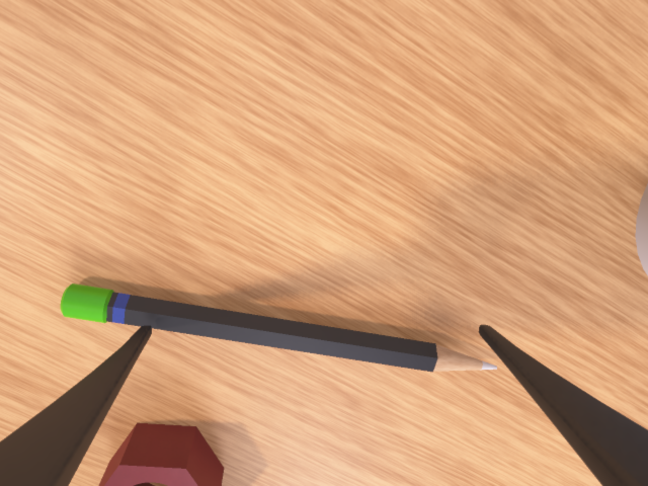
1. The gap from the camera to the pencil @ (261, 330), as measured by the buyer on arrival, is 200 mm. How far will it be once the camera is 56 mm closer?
It works out to 144 mm.
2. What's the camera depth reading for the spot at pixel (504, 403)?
The z-distance from the camera to the spot at pixel (504, 403) is 240 mm.
